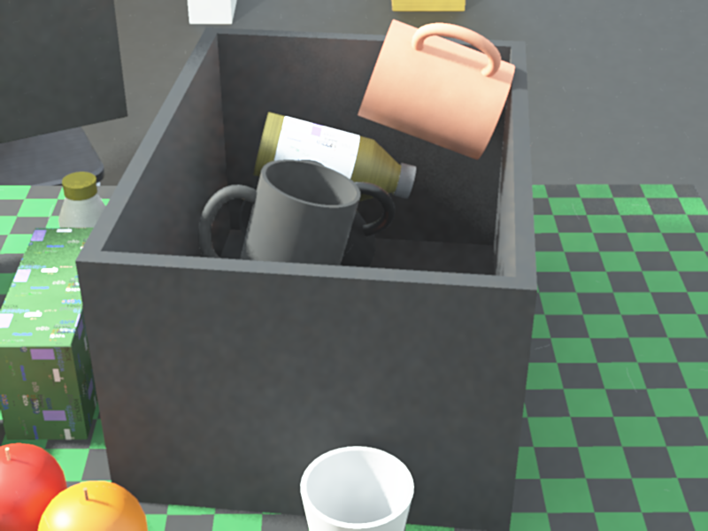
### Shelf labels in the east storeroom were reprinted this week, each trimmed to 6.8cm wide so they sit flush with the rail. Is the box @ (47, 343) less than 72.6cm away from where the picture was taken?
no

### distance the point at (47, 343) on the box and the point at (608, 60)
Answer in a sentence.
Measured in 3D, the distance from the point at (47, 343) on the box to the point at (608, 60) is 319.5cm.

